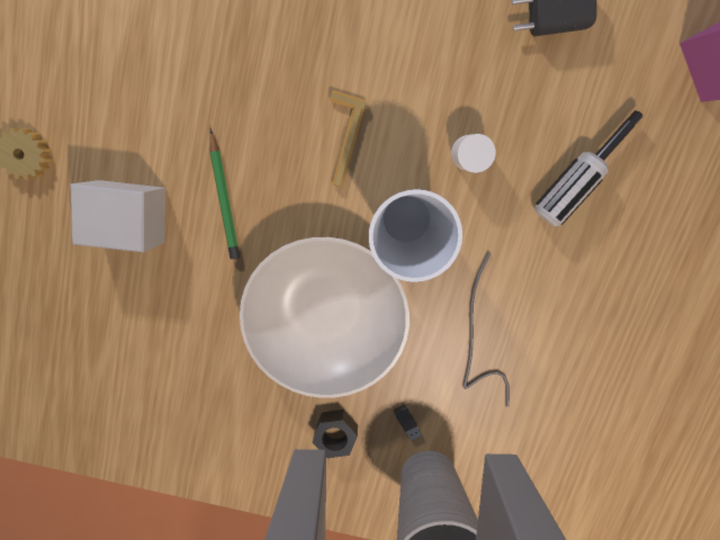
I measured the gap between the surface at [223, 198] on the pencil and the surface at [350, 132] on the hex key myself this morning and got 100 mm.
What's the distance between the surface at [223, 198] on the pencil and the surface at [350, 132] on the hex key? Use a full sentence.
The vector from the surface at [223, 198] on the pencil to the surface at [350, 132] on the hex key has a length of 100 mm.
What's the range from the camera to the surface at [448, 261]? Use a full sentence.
The camera depth at the surface at [448, 261] is 289 mm.
